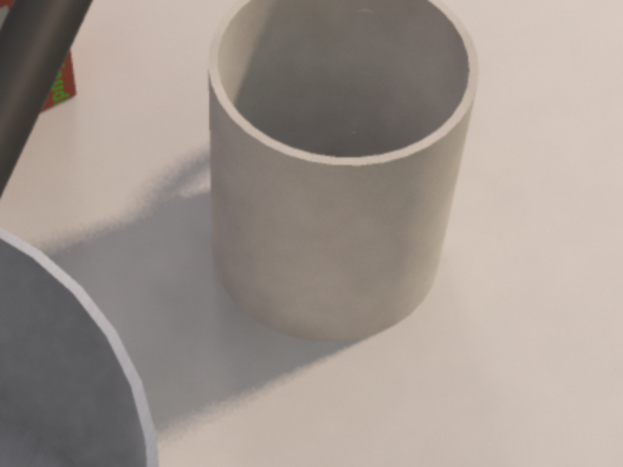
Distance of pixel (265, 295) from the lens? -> I'd say 19.6 inches.
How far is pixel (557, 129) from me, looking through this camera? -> Approximately 22.7 inches.
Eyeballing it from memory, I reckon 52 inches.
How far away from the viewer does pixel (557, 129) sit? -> 22.7 inches.
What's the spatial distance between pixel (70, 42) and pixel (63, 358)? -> About 3.9 inches apart.
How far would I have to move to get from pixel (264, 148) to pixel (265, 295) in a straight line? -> 3.1 inches or so.
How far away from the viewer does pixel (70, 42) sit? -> 17 inches or so.
